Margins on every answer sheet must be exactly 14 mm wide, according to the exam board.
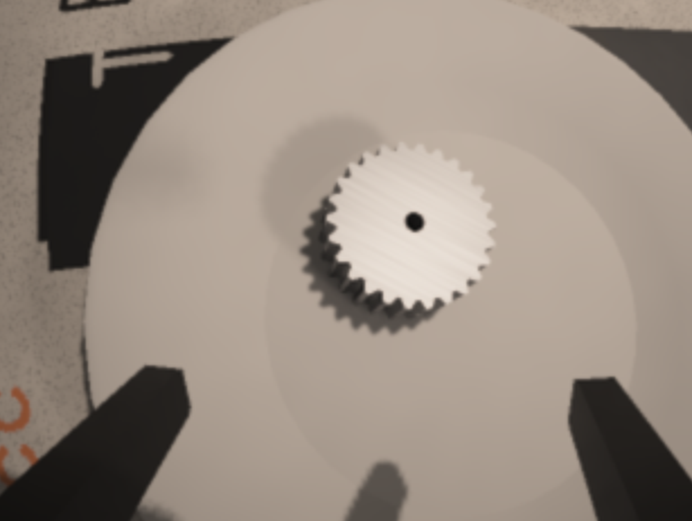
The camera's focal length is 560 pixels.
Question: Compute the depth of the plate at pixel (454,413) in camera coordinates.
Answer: approx. 157 mm

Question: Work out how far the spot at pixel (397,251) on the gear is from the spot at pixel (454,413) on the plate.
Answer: approx. 52 mm

